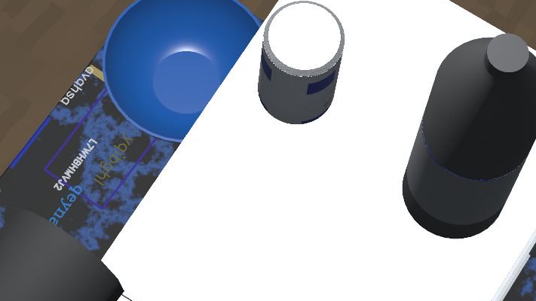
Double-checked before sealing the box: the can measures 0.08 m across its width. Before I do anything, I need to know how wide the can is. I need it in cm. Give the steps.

Physical size: about 8.0 cm (your figure)
Answer: 8.0 cm
